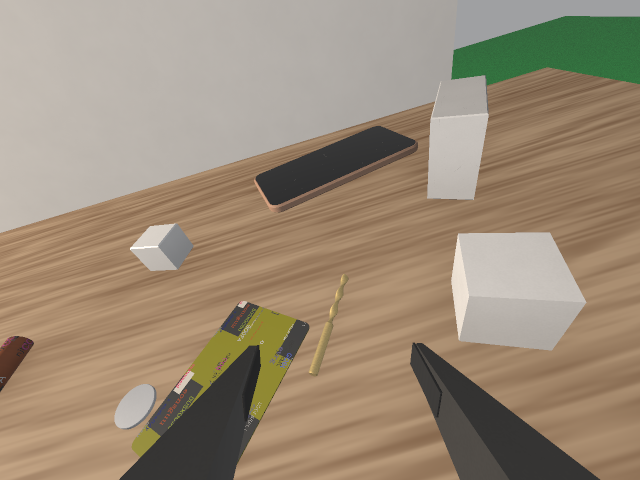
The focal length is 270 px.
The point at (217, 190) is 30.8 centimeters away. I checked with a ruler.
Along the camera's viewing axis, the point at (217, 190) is 30.8 centimeters out.
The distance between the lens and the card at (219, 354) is 15.3 centimeters.
